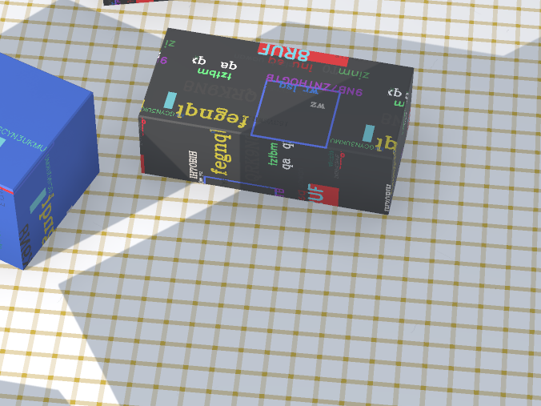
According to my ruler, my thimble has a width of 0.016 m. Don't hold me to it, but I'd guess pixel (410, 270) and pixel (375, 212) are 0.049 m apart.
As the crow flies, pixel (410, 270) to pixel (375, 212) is 0.04 m.
